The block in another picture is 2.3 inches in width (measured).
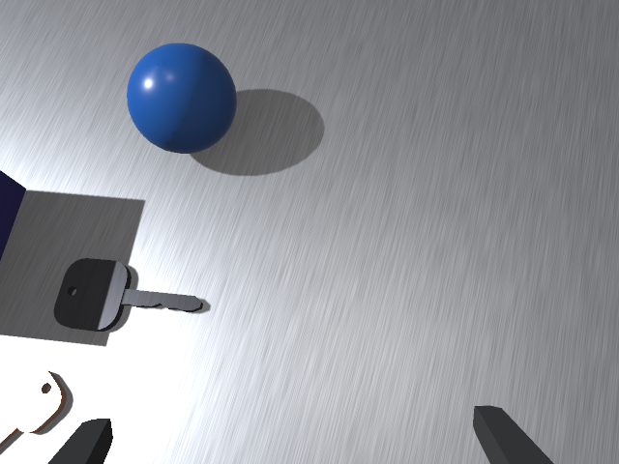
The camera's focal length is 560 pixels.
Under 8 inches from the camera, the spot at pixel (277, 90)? no
